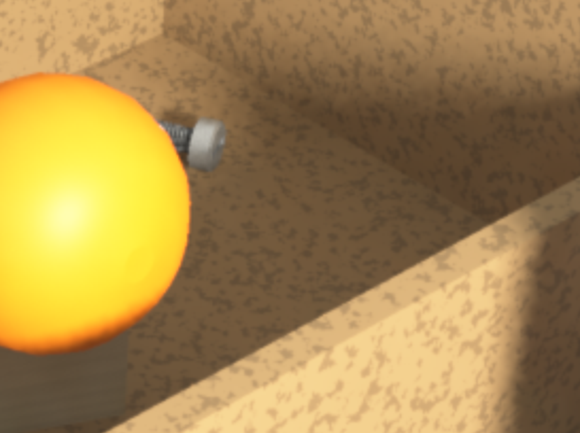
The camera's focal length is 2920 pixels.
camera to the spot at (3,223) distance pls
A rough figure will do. approx. 82 cm
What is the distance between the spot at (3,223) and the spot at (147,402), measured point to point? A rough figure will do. approx. 13 cm
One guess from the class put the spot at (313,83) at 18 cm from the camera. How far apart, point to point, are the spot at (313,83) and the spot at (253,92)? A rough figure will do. approx. 3 cm
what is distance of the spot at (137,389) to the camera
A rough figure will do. approx. 94 cm
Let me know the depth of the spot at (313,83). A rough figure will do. approx. 108 cm
